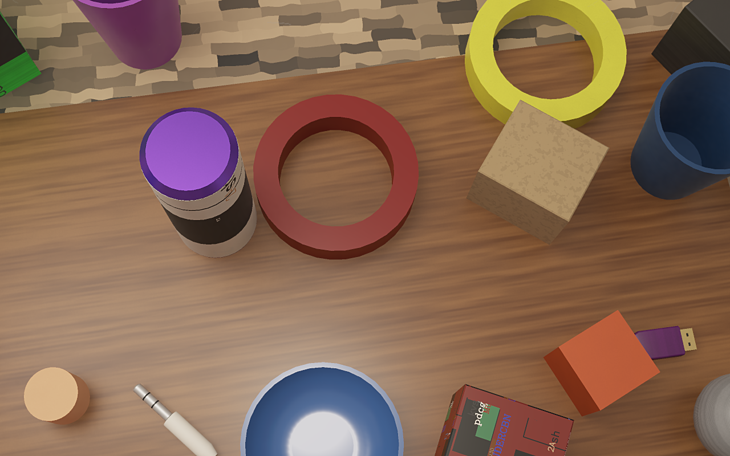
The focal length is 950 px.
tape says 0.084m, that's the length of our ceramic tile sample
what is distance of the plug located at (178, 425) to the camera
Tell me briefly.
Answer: Around 0.589m.
